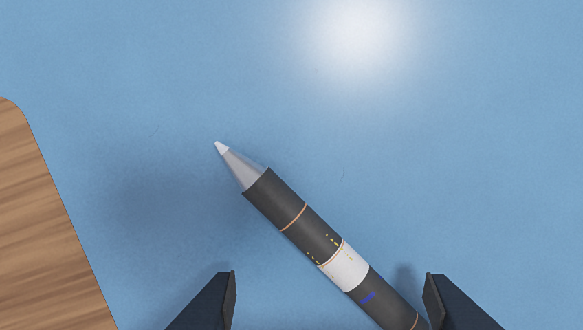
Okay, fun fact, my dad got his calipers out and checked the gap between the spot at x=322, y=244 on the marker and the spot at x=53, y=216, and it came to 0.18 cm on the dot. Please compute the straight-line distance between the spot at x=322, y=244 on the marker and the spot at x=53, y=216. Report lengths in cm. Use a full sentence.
Roughly 10.4 cm. The 0.18 cm figure must have the wrong number or unit.
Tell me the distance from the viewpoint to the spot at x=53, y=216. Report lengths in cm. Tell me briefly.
Around 16.5 cm.
